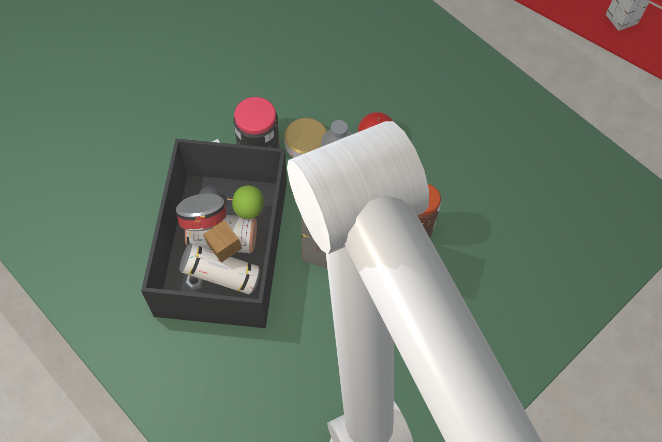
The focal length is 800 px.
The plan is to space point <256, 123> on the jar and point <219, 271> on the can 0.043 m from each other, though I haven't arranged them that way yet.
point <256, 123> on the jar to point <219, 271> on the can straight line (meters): 0.284
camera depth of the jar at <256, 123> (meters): 1.468
